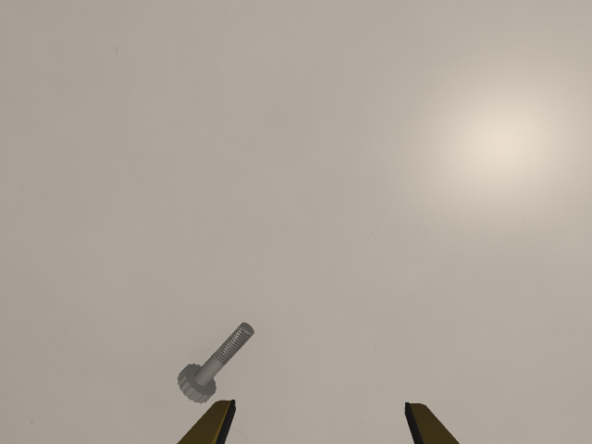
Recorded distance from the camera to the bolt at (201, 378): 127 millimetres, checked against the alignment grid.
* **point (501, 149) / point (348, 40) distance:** 58 millimetres
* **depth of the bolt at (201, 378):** 127 millimetres
